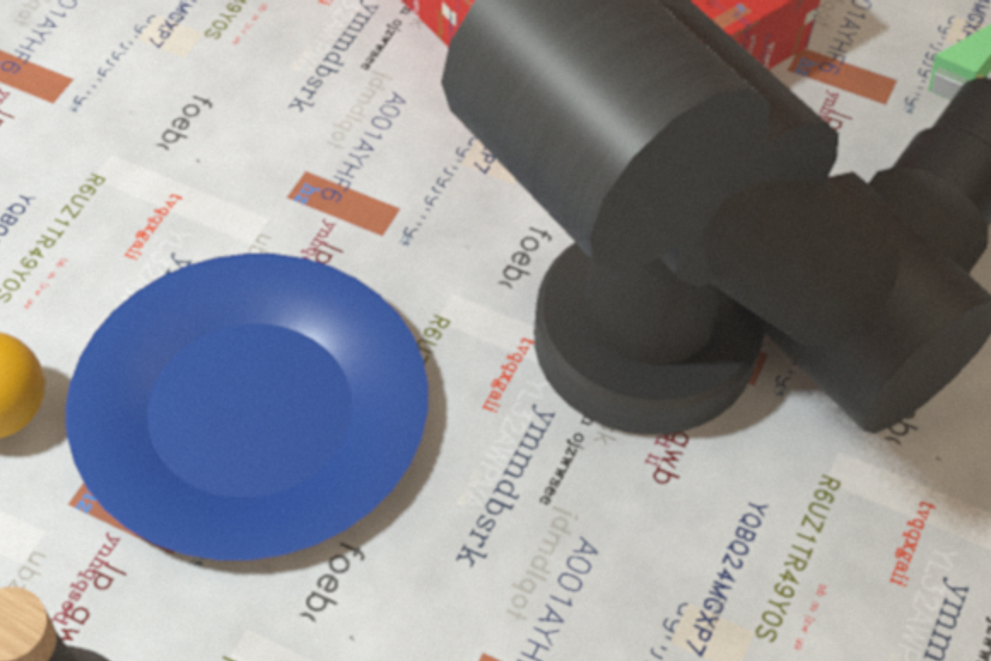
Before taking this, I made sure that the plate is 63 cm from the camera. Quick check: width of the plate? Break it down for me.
Distance from the camera ≈ 63.0 cm, as given
Edges: (65, 406), (426, 406)
Size in pixels = 426 - 65 = 361 px
Focal length ≈ 1530 px
Actual size = distance from the camera * size in pixels / focal length = 63.0 * 361 / 1530 = 14.9 cm
